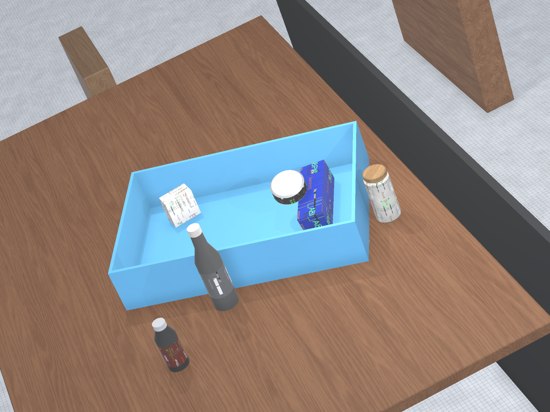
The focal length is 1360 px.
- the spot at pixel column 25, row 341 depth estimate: 3.29 m.
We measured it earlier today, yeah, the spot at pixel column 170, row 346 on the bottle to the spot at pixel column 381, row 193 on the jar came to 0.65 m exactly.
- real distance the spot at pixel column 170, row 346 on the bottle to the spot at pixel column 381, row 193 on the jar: 0.65 m.
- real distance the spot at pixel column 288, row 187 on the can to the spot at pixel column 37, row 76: 3.13 m.
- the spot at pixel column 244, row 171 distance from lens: 3.73 m.
